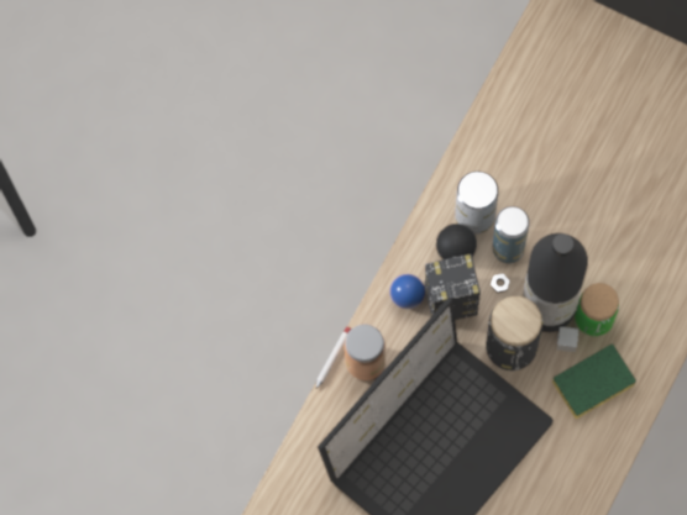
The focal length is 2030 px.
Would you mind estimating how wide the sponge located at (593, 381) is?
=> 0.07m, roughly.
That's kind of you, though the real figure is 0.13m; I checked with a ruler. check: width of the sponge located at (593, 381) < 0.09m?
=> No.
